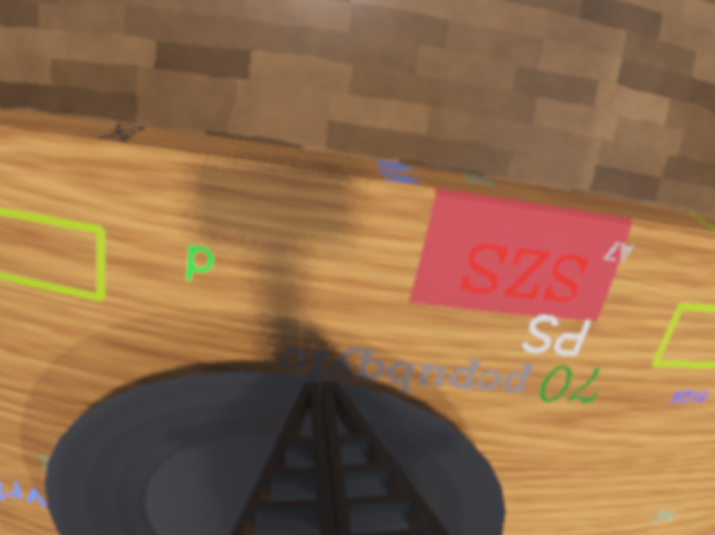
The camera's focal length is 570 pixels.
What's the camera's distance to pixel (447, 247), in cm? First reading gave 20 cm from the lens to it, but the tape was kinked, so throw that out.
21.6 cm
